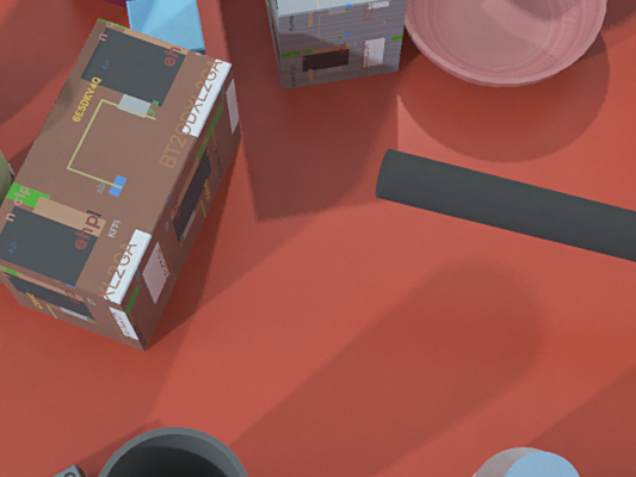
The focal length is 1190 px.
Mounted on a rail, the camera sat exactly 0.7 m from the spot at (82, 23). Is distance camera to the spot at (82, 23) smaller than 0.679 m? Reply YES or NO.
NO.
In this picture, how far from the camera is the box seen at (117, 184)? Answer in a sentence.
The scene depth at the box seen at (117, 184) is 0.569 m.
